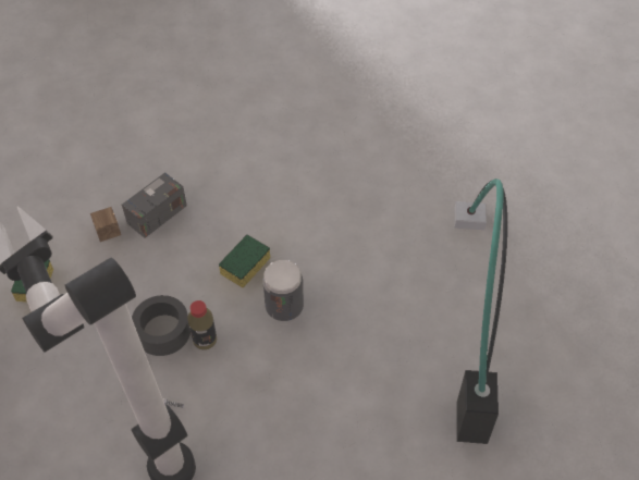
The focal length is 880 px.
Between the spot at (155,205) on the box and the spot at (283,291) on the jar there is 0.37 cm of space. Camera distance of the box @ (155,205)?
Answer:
Its depth is about 1.85 m.
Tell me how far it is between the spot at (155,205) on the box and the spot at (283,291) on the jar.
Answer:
It looks closer to 0.37 m, so I'd double-check that 0.37 cm.
